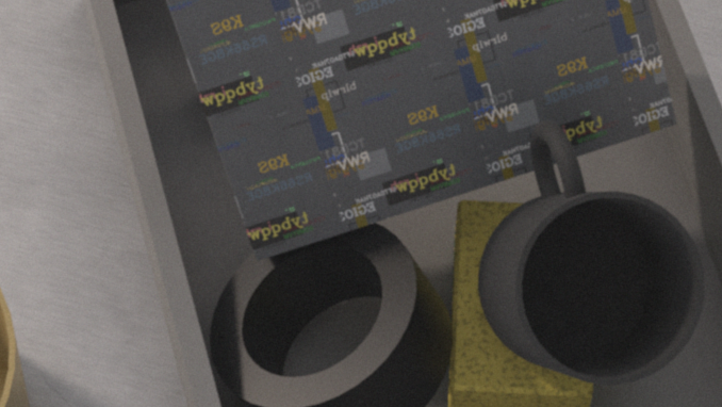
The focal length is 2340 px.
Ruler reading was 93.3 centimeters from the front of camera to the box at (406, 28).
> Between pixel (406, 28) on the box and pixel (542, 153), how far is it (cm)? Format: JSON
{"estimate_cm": 7.5}
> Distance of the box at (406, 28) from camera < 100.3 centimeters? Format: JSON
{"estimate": true}
